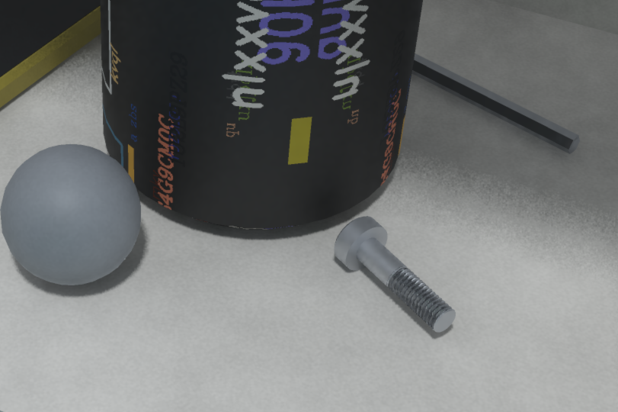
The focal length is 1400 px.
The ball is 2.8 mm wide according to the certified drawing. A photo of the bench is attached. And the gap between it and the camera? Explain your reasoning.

2.8 mm can't be right, so I'll go by the picture.
Physical span ~ 2.8 cm
Endpoints: (1, 214), (140, 214)
Span in the image = 140 - 1 = 139 px
Depth = focal length * physical span / span in the image = 1400 * 2.8 / 139 = 28.2 cm
